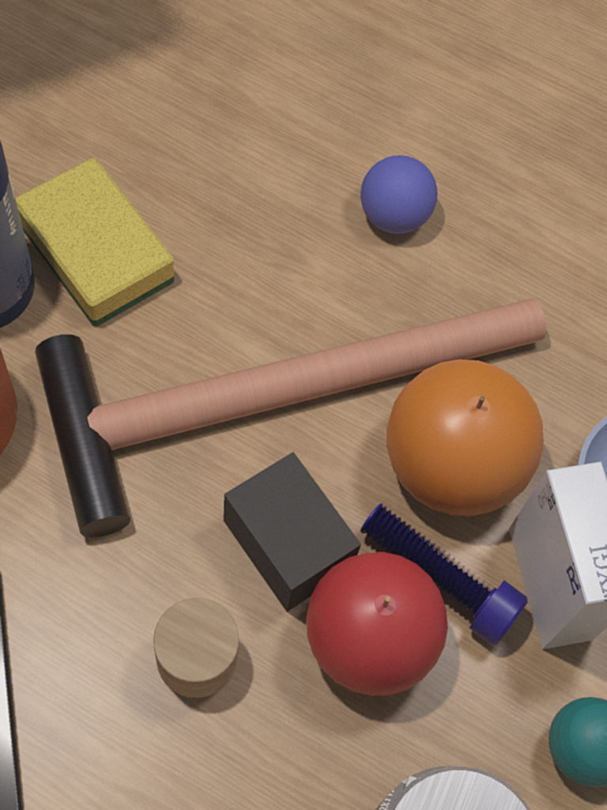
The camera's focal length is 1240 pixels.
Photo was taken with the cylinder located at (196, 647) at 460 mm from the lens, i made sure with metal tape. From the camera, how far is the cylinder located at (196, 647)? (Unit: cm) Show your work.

Depth = 46.0 cm, as given
So the depth is 46.0 cm.
